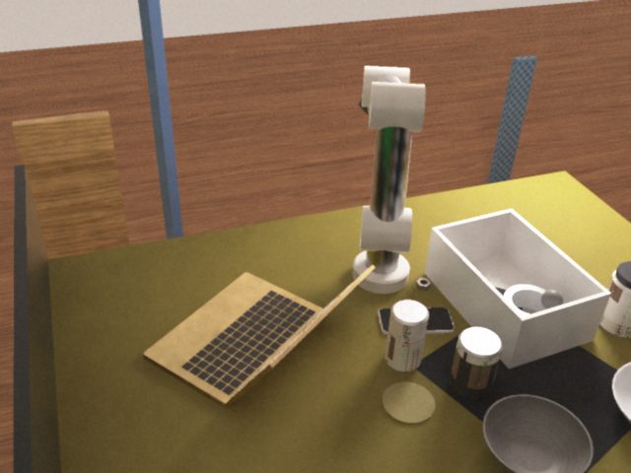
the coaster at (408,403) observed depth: 118 centimetres
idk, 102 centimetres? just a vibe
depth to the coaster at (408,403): 118 centimetres
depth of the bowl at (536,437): 113 centimetres
